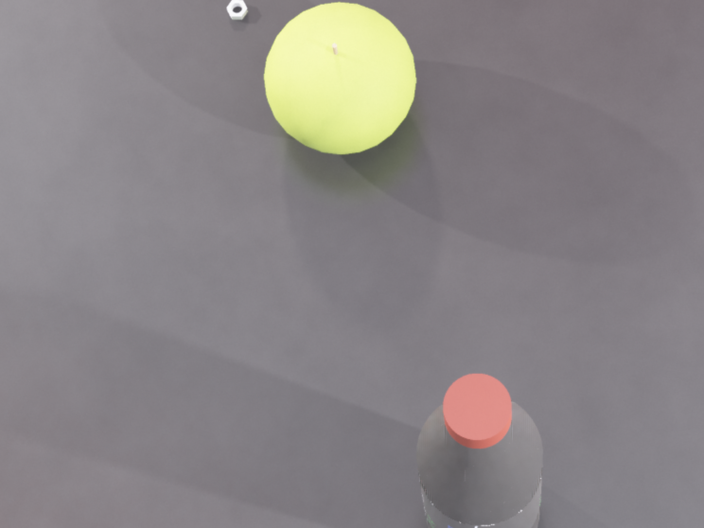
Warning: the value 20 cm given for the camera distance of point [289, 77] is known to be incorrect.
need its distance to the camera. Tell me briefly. Close to 132.7 cm.
